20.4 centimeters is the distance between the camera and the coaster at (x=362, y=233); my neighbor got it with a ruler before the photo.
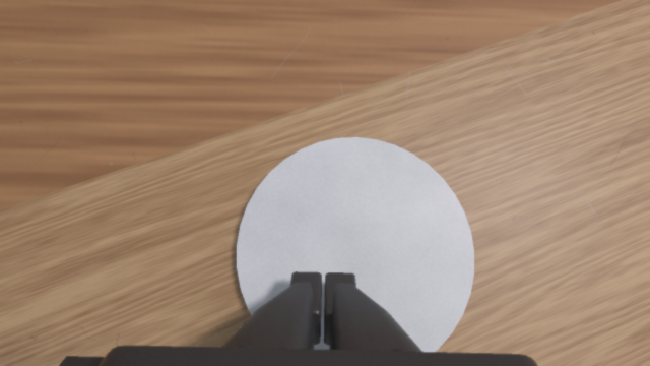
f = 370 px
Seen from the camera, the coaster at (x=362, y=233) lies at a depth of 20.4 centimeters.
